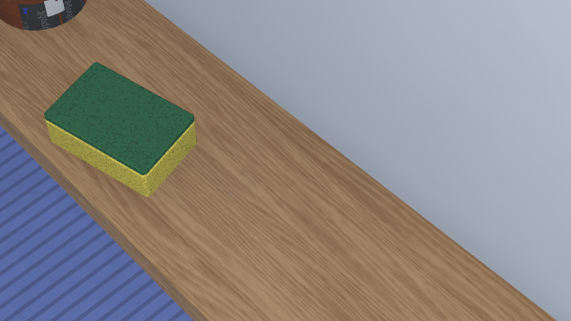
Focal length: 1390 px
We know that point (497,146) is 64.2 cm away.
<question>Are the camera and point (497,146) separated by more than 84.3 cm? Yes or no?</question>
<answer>no</answer>
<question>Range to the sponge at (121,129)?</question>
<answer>74.6 cm</answer>
